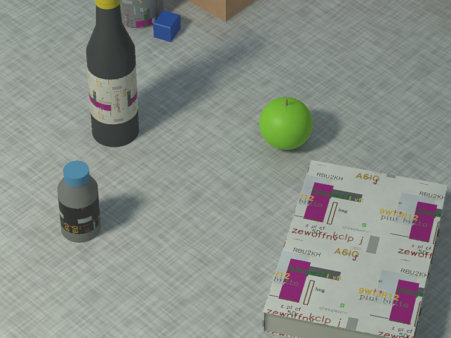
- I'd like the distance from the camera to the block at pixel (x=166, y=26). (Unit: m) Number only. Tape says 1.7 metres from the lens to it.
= 1.7
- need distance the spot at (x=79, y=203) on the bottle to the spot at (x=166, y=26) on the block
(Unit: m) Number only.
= 0.29
